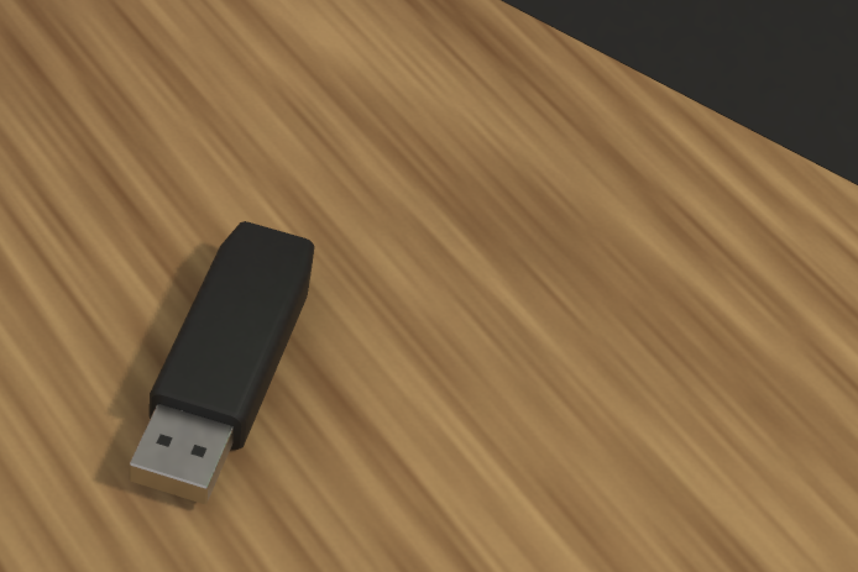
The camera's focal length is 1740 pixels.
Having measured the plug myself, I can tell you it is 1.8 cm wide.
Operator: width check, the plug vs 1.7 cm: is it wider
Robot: Yes.
